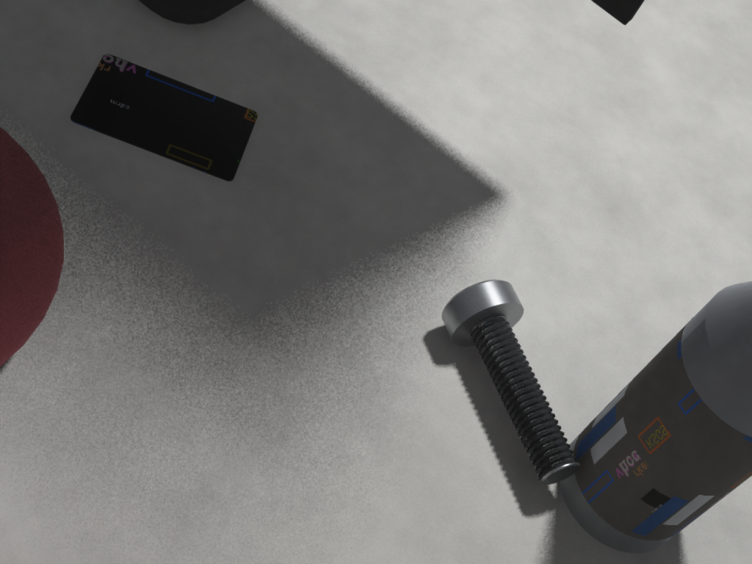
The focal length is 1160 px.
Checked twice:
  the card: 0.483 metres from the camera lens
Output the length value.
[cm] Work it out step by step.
Distance ≈ 48.3 cm (as stated)
Edge pixels: (86, 86), (245, 147)
Size in the image = √((245 − 86)² + (147 − 86)²) = 170 px
True size = distance × size in the image / focal length = 48.3 × 170 / 1160 = 7.1 cm
